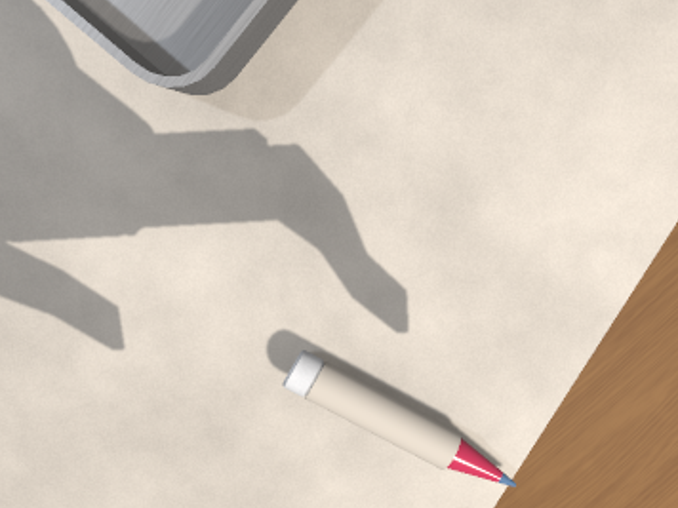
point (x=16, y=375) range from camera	22.9 centimetres
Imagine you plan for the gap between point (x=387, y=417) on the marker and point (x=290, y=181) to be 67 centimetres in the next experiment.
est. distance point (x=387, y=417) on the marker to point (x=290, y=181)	8.6 centimetres
